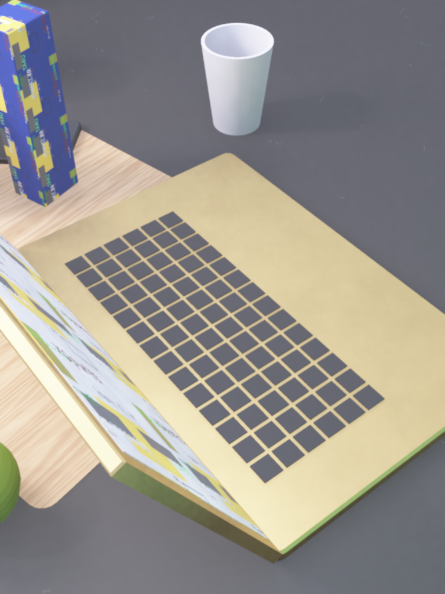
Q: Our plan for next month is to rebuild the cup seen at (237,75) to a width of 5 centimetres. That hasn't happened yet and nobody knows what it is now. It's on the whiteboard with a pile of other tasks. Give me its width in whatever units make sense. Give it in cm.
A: 6 centimetres
